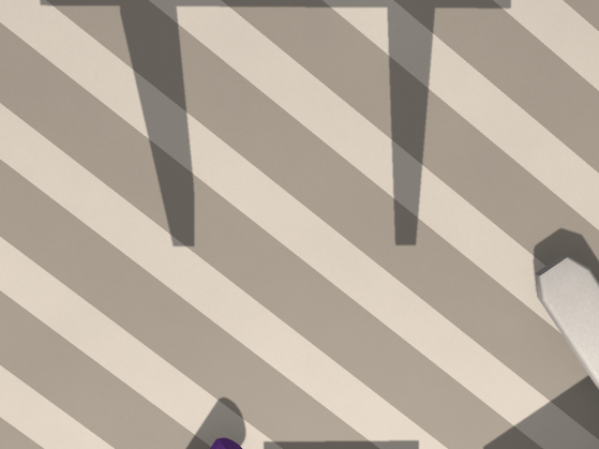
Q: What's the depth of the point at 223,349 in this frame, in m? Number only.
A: 0.202
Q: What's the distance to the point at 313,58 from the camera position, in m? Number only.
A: 0.195
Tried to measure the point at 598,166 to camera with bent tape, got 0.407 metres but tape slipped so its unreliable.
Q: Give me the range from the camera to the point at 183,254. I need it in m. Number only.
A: 0.2
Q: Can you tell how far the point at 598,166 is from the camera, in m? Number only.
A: 0.197
